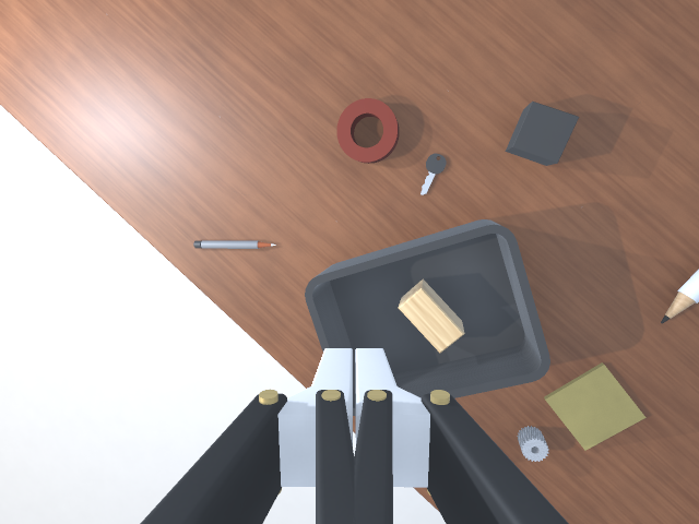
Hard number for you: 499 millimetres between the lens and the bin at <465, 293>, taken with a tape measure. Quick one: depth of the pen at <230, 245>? That's 540 millimetres.
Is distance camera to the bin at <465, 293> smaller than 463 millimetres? No
